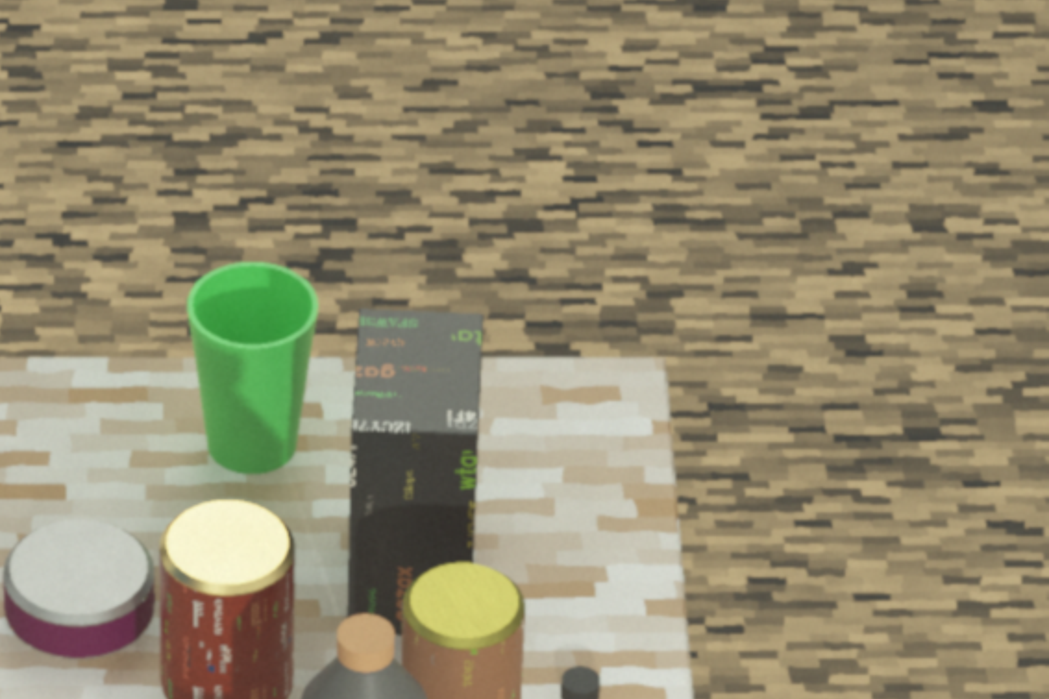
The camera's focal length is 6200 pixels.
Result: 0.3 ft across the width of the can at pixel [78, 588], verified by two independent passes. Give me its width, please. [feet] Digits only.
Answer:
0.3
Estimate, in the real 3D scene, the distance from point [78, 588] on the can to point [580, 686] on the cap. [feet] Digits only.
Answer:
1
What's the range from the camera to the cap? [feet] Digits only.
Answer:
12.3
